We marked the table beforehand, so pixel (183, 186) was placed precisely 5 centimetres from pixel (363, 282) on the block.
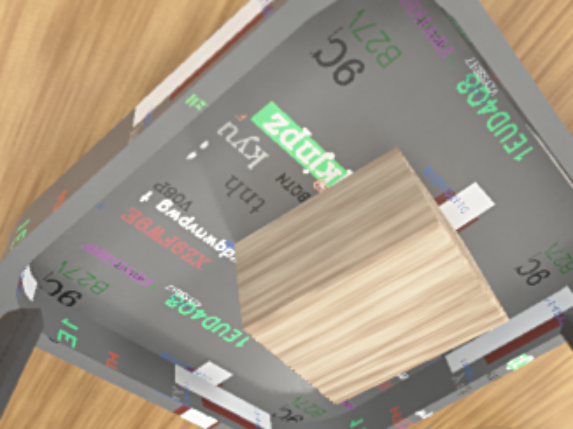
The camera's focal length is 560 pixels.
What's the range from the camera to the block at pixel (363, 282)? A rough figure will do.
It's 13 centimetres away.

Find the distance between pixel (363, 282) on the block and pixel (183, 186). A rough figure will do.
No need to estimate: it's 5 centimetres.

